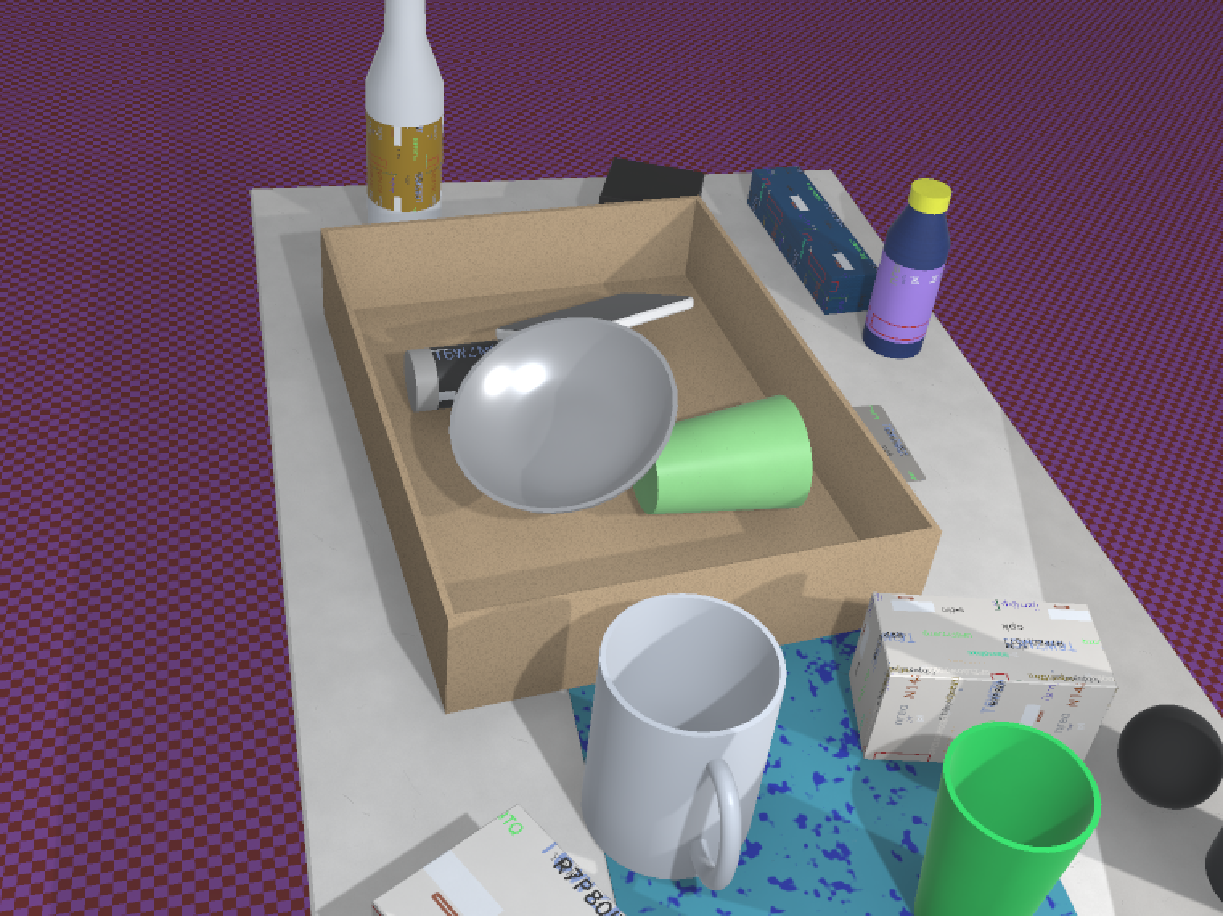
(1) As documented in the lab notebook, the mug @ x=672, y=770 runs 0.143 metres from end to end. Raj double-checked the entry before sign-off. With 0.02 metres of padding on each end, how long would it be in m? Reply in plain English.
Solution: That comes to 0.183 metres.
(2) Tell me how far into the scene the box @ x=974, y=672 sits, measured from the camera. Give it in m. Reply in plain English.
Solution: That's 0.755 metres.
